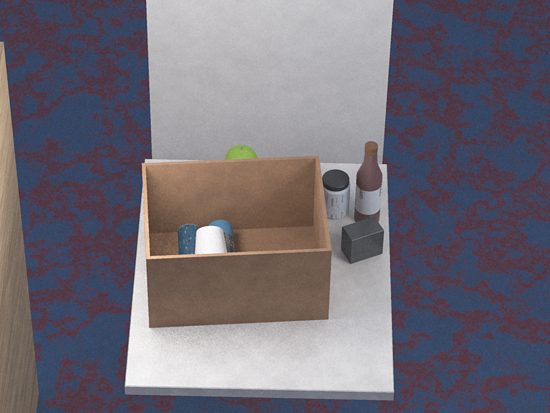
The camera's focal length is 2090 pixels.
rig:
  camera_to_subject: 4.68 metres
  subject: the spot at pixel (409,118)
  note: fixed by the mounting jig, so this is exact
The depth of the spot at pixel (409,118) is 4.68 metres.
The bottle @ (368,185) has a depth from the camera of 3.45 metres.
